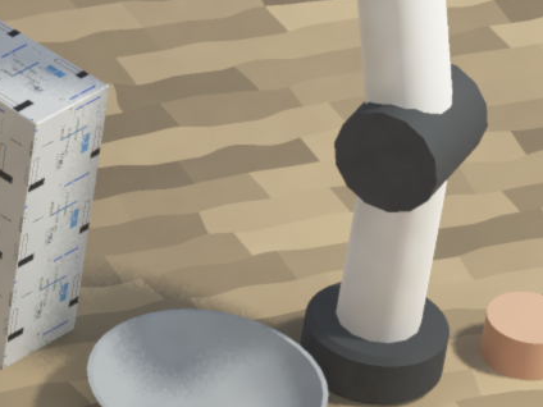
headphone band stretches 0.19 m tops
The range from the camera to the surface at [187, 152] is 4.05 m.
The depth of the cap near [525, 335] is 3.89 m.
